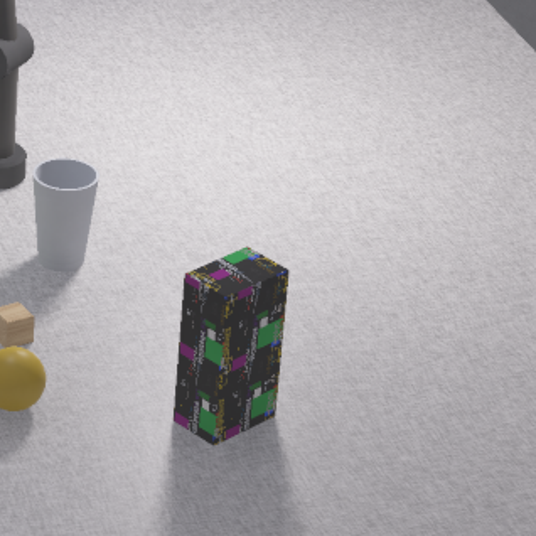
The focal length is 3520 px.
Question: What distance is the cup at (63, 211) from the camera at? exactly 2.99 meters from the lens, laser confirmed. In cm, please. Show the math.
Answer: Depth = 299.0 cm (your figure)
So the depth is 299.0 cm.
